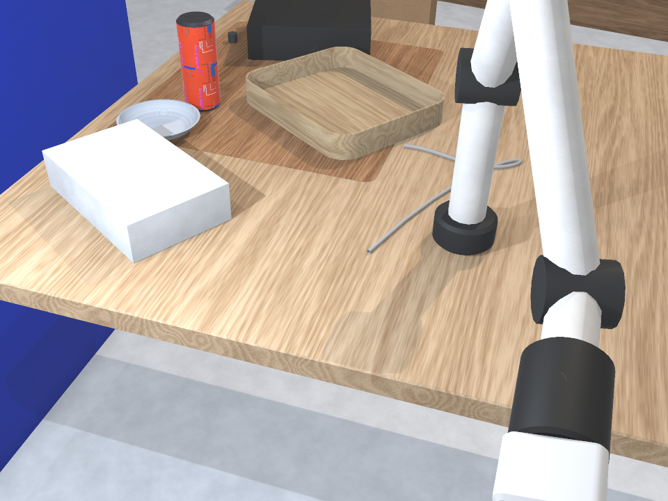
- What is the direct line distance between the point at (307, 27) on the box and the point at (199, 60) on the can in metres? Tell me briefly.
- 0.245 metres or so.
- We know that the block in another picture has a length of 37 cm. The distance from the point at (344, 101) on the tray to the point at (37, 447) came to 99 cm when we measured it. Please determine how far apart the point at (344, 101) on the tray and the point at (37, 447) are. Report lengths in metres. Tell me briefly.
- It comes to 0.99 metres.
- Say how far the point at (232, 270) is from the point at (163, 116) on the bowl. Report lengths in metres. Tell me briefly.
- 0.37 metres
